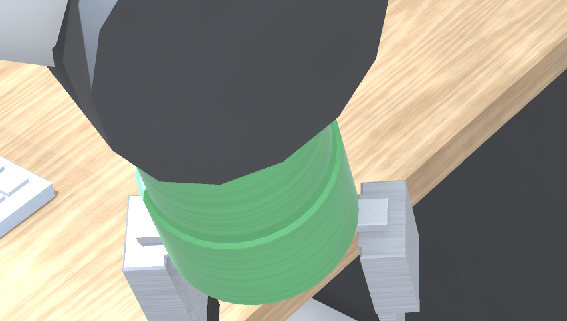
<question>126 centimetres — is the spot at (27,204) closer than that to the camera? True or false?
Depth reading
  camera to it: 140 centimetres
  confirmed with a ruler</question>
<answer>false</answer>
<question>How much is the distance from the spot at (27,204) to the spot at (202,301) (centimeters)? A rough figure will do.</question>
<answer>about 36 centimetres</answer>
